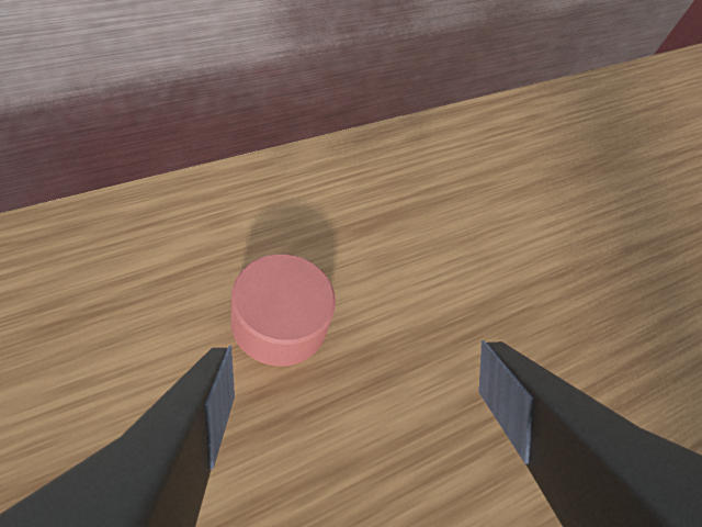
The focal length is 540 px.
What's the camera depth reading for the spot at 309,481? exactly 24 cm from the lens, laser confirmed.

24 cm

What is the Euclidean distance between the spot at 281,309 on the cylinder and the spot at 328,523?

roughly 9.6 cm

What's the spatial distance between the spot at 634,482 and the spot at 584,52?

roughly 102 cm

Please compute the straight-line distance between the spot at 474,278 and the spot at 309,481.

roughly 15.2 cm

